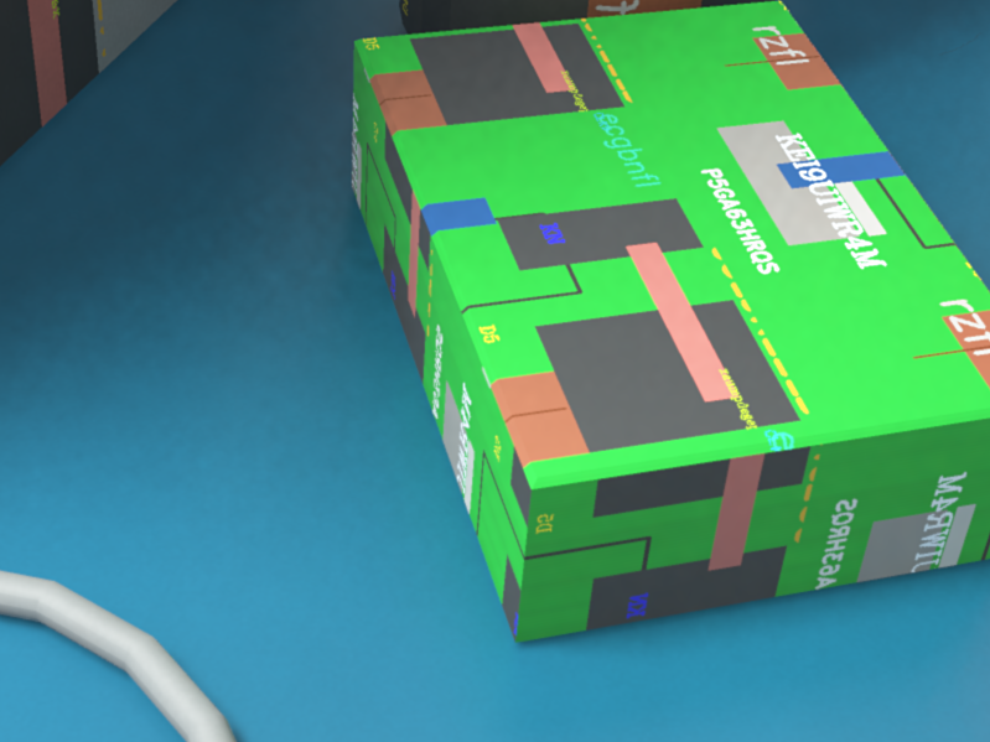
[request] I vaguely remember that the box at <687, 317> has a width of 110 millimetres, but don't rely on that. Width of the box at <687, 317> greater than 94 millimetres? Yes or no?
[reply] No
